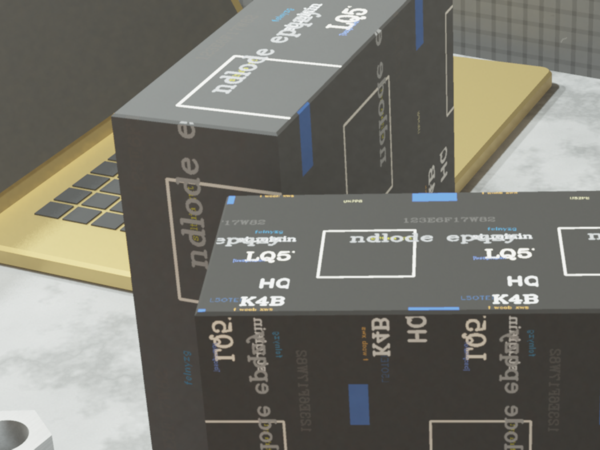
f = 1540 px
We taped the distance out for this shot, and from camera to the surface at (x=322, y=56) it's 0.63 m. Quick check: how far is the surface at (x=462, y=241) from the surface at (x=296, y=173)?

It comes to 0.103 m.

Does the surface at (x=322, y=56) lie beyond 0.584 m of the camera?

Yes

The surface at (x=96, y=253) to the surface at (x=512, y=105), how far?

0.363 m

